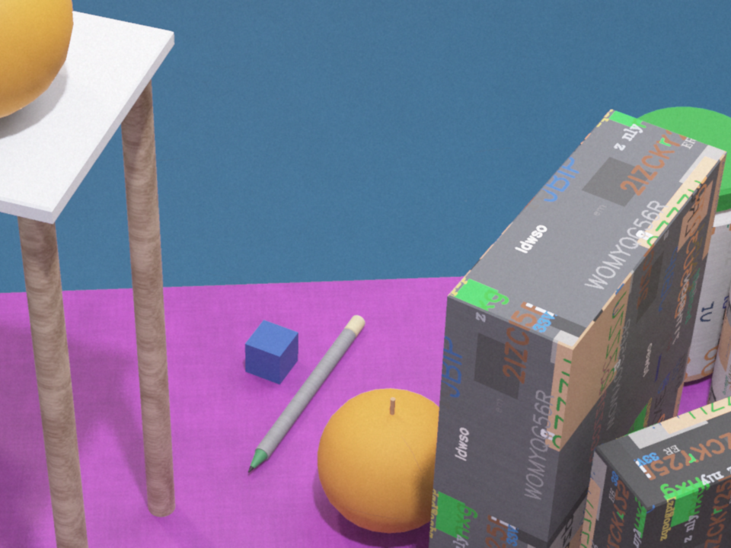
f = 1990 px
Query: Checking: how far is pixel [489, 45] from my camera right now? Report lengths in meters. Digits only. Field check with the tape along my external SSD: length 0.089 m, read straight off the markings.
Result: 2.471
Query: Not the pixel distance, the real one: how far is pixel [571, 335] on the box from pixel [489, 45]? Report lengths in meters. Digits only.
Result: 1.678
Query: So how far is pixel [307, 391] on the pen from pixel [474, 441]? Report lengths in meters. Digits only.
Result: 0.218
